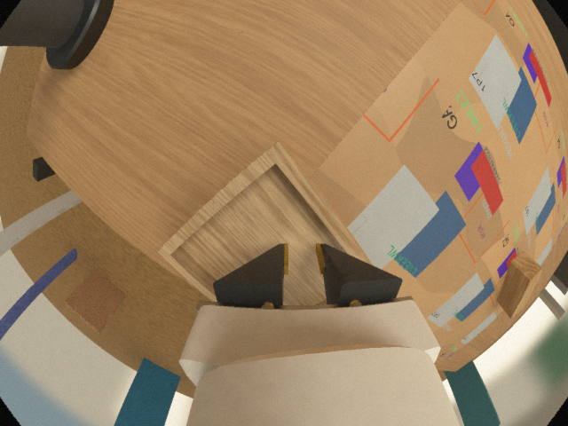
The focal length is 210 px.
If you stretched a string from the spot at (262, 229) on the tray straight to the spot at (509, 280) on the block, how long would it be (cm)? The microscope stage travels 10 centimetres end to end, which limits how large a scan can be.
Around 33 centimetres.
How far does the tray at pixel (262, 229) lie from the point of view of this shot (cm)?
Around 14 centimetres.
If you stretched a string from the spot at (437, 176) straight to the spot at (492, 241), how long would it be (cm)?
Around 12.4 centimetres.
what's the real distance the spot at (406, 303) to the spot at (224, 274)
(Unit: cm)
Around 13.3 centimetres.
